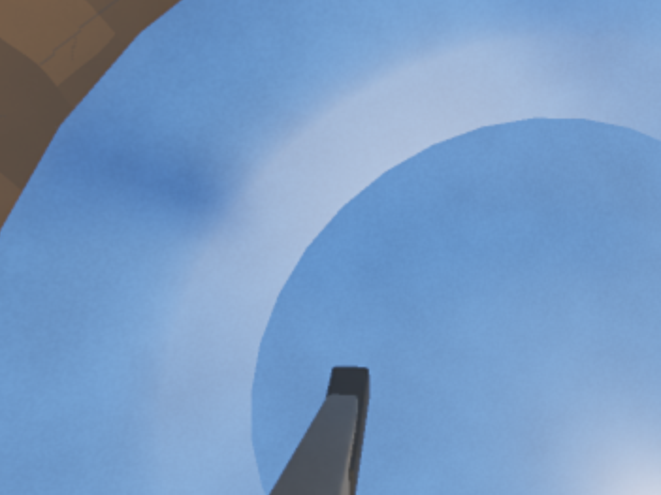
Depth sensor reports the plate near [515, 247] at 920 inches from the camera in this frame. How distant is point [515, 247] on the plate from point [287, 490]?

3.2 inches.

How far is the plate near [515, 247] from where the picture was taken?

I think there's been a mix-up: it looks like 6.3 inches, not 920 inches.

